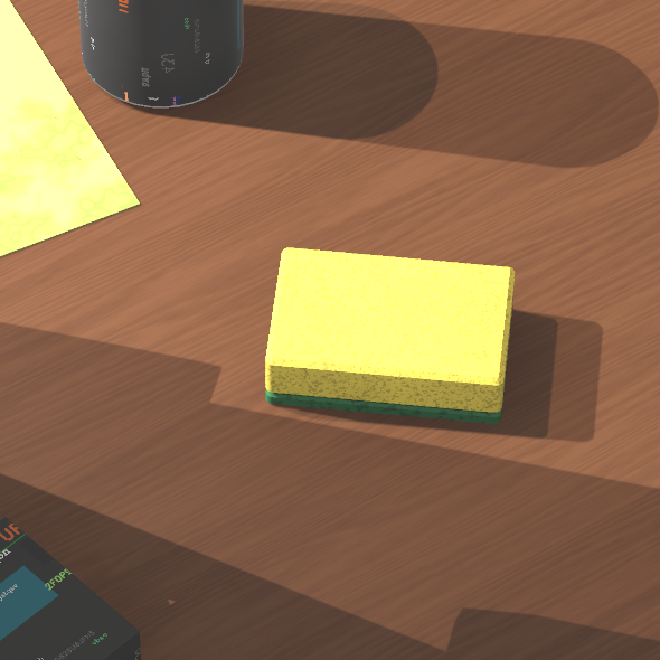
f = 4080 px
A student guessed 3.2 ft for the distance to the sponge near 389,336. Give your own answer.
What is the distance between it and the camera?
5.1 ft
